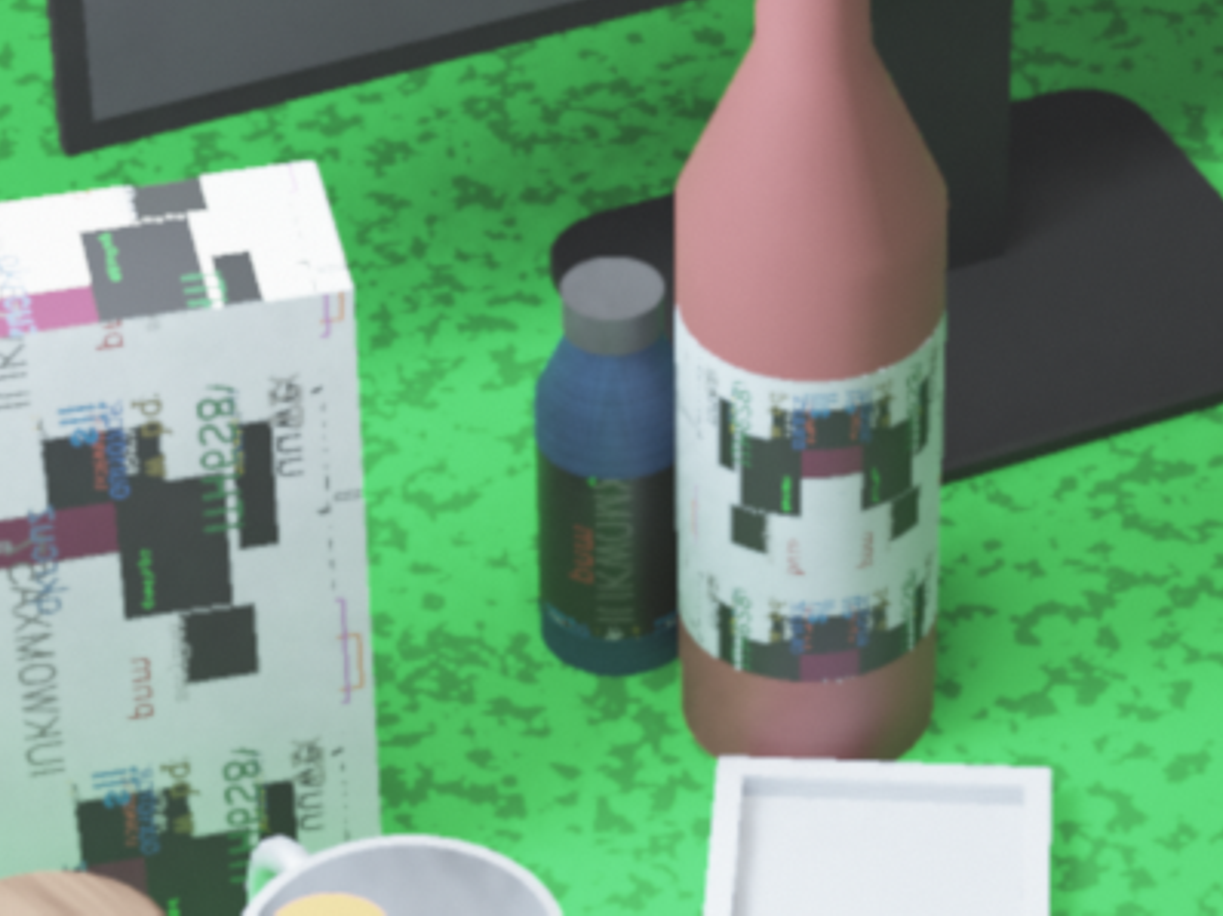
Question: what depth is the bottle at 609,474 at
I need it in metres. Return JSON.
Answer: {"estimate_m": 1.64}

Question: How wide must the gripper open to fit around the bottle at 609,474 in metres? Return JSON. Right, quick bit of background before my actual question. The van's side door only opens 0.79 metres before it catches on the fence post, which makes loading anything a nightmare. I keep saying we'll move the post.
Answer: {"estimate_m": 0.04}

